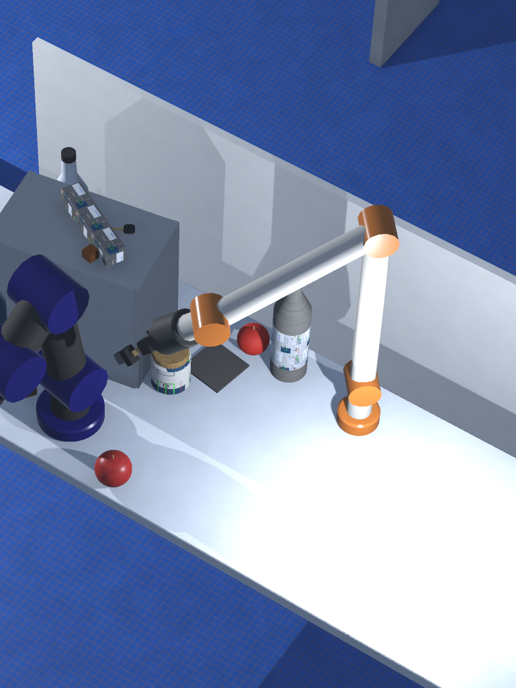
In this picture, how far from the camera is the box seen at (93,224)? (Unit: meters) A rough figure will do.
The depth of the box seen at (93,224) is 4.4 m.
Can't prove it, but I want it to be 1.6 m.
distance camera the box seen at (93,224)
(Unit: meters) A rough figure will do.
The box seen at (93,224) is at a depth of 4.4 m.
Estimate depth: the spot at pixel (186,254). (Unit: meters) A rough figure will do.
The range from the camera to the spot at pixel (186,254) is 5.2 m.
